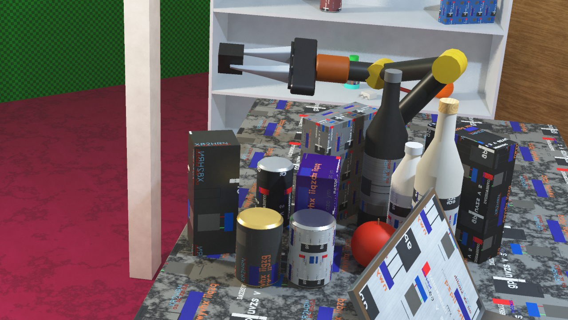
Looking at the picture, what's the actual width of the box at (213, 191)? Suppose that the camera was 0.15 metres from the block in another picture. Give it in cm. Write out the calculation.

Depth ≈ 136.4 cm
Edge pixels: (187, 192), (238, 193)
Apparent size = √((238 − 187)² + (193 − 192)²) = 51 px
Focal length ≈ 810 px
Real size = depth × apparent size / focal length = 136.4 × 51 / 810 = 8.6 cm
